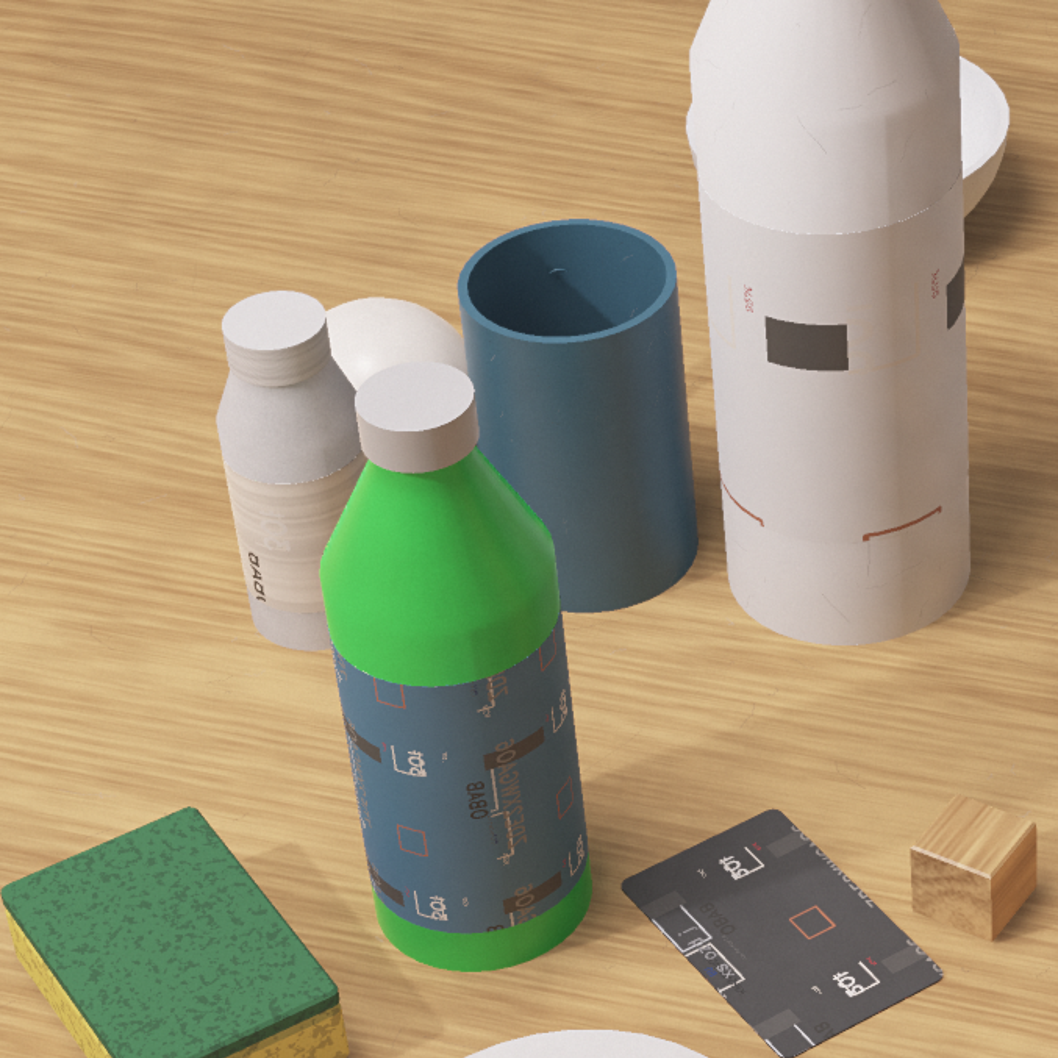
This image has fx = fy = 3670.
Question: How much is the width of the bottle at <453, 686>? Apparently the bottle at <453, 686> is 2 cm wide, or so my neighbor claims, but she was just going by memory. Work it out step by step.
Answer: Distance ~ 96.5 cm
Opposite edges: (339, 684), (564, 648)
Size in the image = sqrt((564 - 339)**2 + (684 - 648)**2) = 228 px
True size = distance * size in the image / focal length = 96.5 * 228 / 3670 = 6.0 cm
